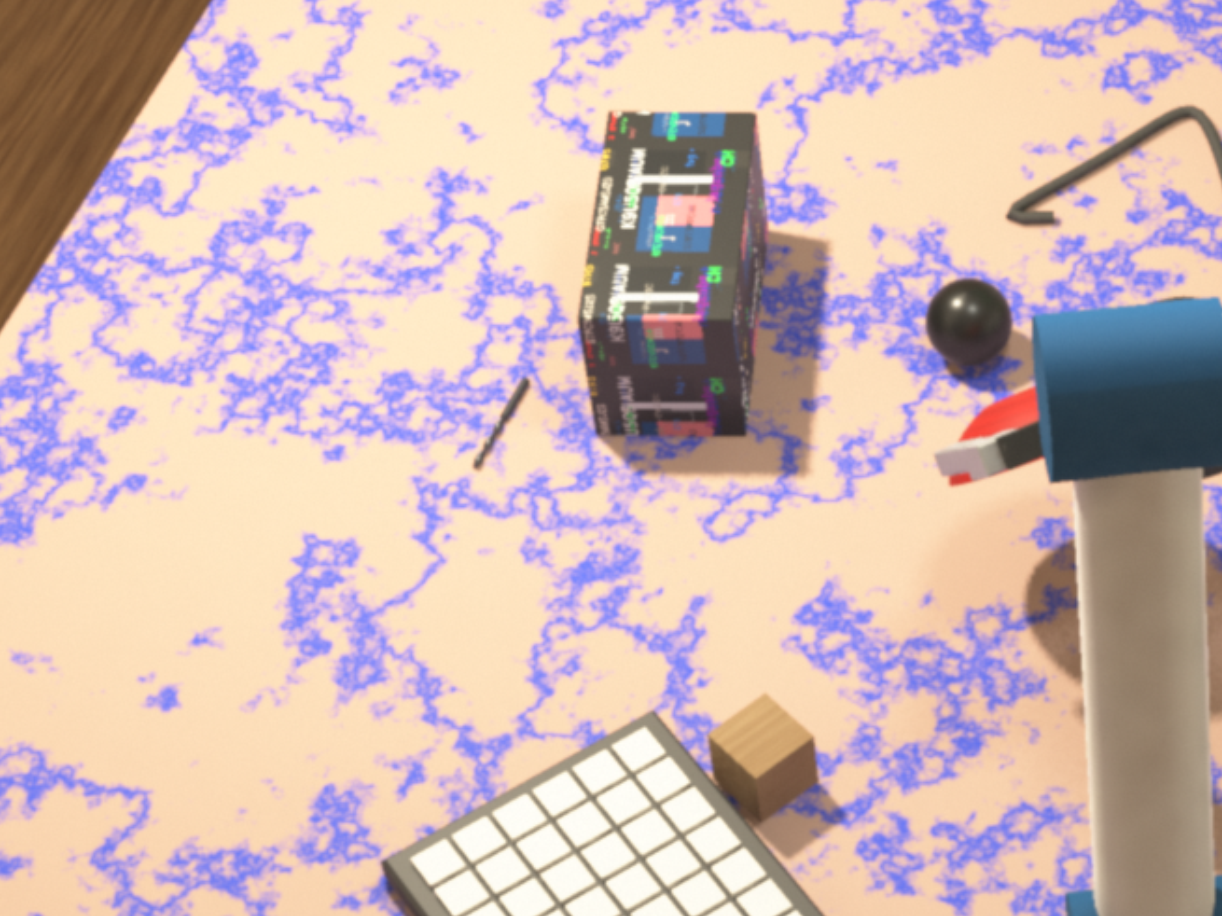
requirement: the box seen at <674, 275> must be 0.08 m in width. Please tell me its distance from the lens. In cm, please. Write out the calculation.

Physical size: about 7.8 cm
Edge pixels: (586, 263), (761, 282)
Size in the image = sqrt((761 - 586)^2 + (282 - 263)^2) = 176 px
Focal length: about 3860 px
Depth = focal length * physical size / size in the image = 3860 * 7.8 / 176 = 171.1 cm
